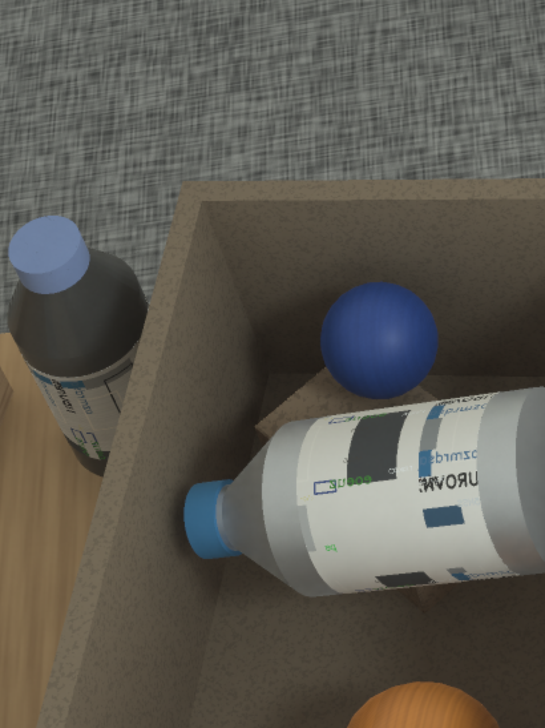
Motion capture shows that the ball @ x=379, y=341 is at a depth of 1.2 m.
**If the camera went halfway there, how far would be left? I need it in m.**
0.6 m.

